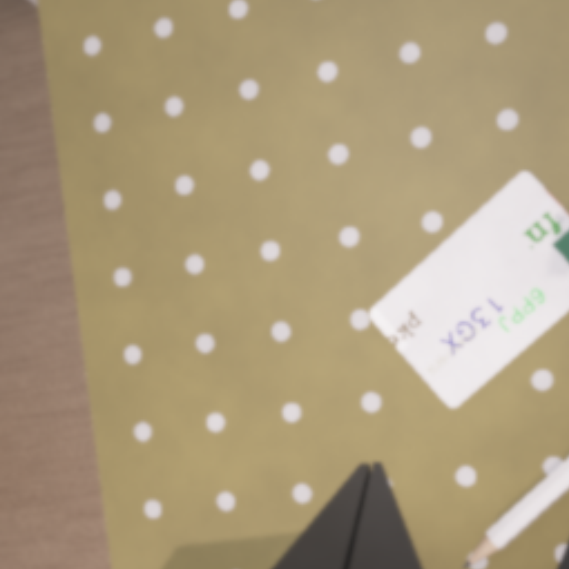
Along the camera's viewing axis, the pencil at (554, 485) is 5.4 inches out.
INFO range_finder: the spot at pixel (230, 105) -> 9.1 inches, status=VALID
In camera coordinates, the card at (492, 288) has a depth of 6.7 inches.
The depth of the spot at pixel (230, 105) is 9.1 inches.
